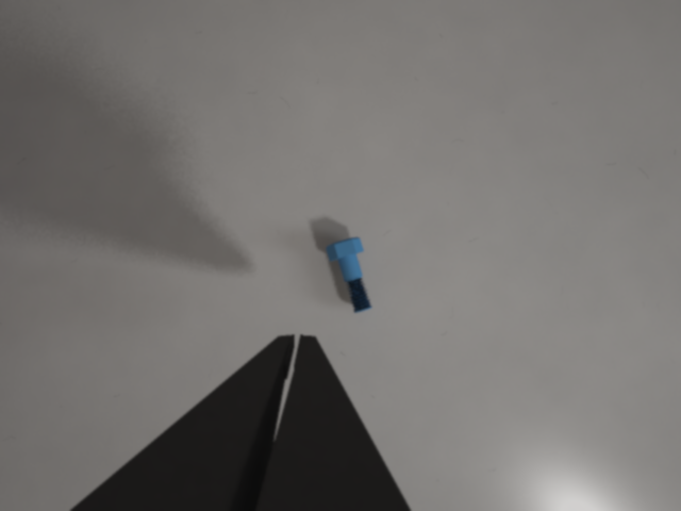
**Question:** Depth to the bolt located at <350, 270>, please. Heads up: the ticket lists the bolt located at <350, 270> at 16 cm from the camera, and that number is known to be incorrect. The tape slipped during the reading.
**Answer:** 15 cm.

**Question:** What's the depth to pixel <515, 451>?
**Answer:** 16 cm.

